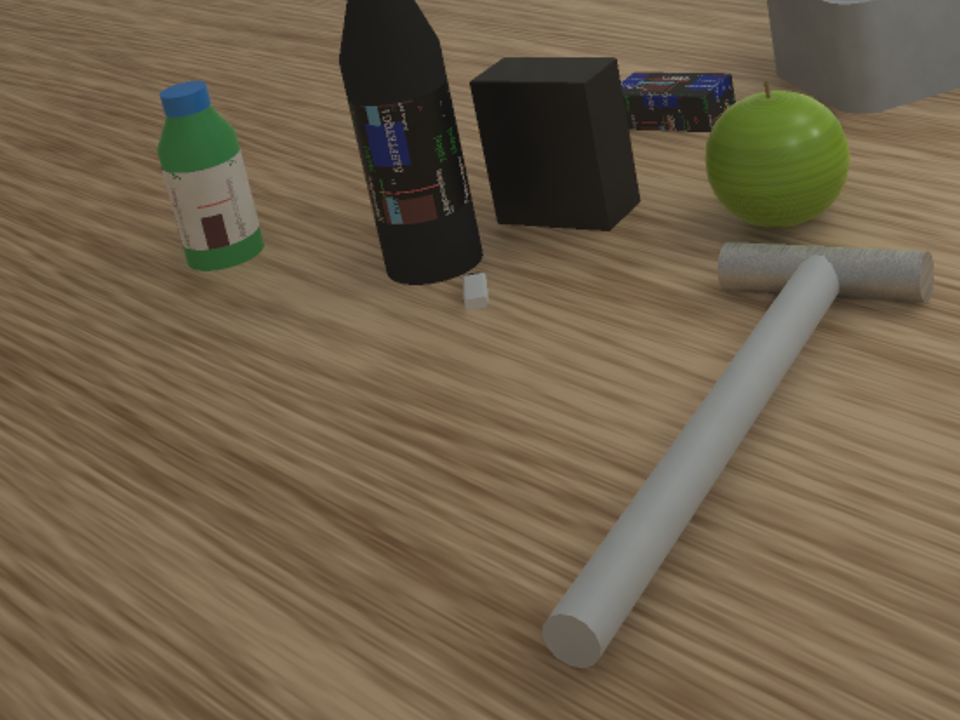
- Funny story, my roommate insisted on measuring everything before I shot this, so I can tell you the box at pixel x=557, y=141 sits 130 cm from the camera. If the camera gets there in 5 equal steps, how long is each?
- 26 cm
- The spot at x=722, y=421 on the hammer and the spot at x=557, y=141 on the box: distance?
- about 37.8 cm
